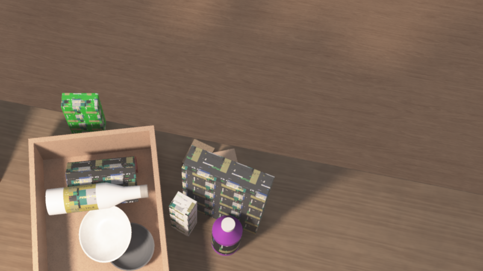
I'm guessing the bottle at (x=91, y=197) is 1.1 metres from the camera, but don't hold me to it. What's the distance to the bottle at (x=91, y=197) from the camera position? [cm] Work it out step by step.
Physical size ≈ 5.7 cm
Edge pixels: (95, 184), (98, 209)
Size in the image = √((98 − 95)² + (209 − 184)²) = 25 px
Focal length ≈ 730 px
Distance = focal length × physical size / size in the image = 730 × 5.7 / 25 = 166.4 cm
